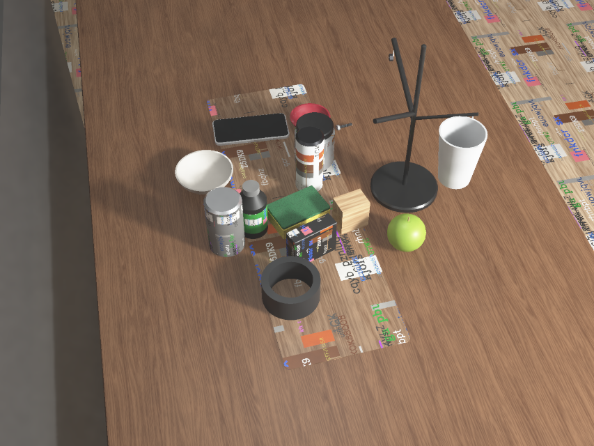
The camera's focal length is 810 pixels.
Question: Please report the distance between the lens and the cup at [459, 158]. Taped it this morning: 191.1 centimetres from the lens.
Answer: 191.1 centimetres

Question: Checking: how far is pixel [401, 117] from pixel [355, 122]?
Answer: about 42.8 centimetres

